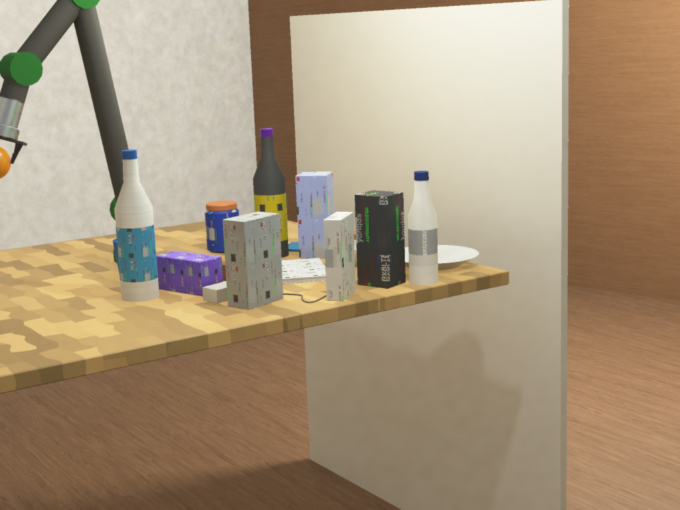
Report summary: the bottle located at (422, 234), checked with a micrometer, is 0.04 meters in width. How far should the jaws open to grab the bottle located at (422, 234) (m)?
0.04 meters
